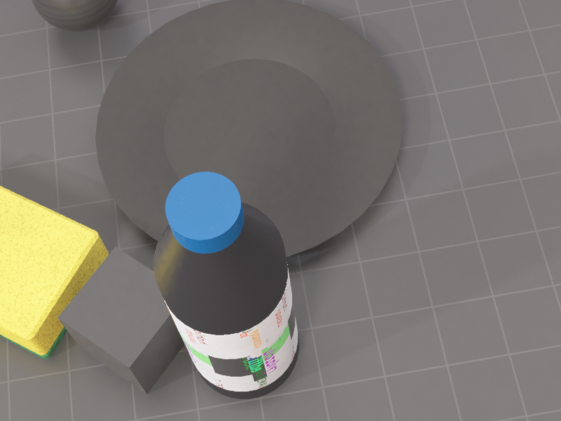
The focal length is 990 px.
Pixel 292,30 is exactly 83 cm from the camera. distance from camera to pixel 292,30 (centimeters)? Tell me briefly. The camera is 83 cm from pixel 292,30.
